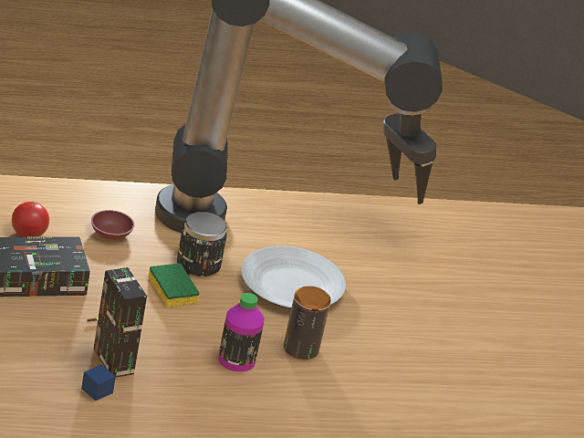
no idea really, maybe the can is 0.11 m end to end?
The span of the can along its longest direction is 0.13 m.
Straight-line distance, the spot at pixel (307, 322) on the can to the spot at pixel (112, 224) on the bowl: 0.5 m.
